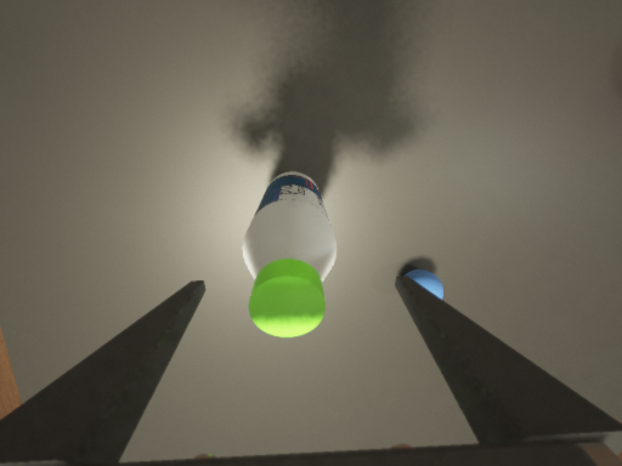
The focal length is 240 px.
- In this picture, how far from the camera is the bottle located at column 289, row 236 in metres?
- 0.113 m
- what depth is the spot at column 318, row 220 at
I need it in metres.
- 0.128 m
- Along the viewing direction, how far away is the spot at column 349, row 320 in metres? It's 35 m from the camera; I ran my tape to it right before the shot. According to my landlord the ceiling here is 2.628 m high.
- 35 m can't be right. It looks like about 0.3 m.
